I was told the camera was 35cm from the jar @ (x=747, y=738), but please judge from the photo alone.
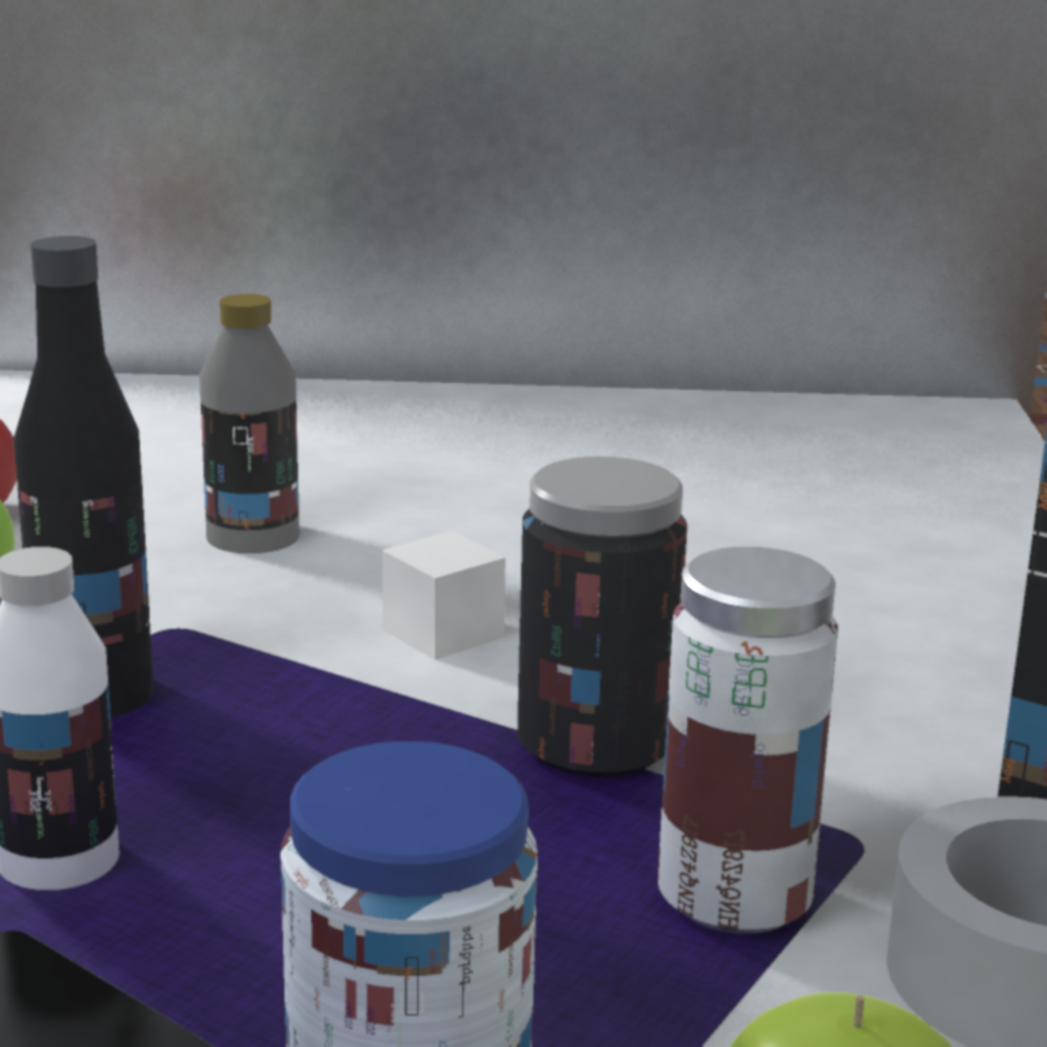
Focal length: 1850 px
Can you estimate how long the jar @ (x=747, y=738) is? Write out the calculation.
Depth ≈ 72.3 cm
Endpoints: (726, 932), (763, 546)
Size in the image = √((763 - 726)² + (932 - 546)²) = 388 px
True size = depth · size in the image / focal length = 72.3 · 388 / 1850 = 15.2 cm
